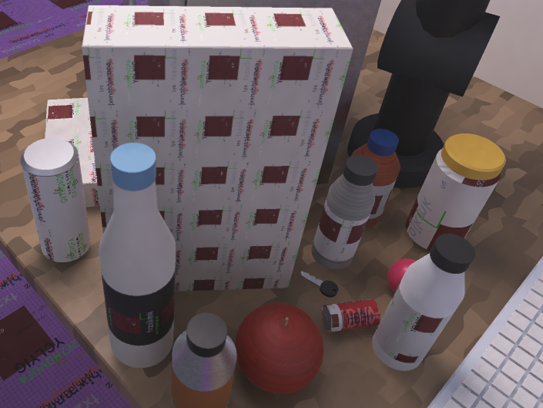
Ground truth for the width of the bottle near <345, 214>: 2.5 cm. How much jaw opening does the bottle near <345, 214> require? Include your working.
True span ≈ 2.5 cm (your figure)
So the width is 2.5 cm.
